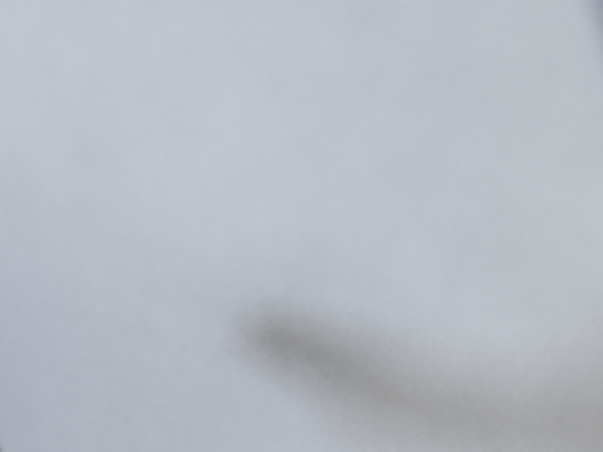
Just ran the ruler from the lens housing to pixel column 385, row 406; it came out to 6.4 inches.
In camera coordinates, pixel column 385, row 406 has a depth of 6.4 inches.
